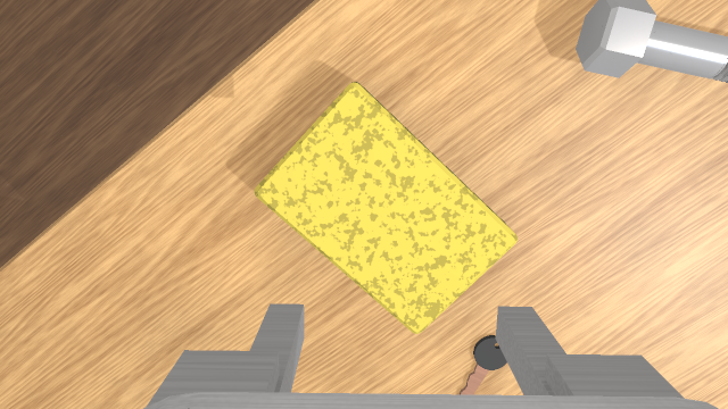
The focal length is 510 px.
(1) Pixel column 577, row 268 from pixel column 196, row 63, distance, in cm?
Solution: roughly 90 centimetres
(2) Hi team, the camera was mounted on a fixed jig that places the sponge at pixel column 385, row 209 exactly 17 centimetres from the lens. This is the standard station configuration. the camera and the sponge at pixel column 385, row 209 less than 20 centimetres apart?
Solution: yes
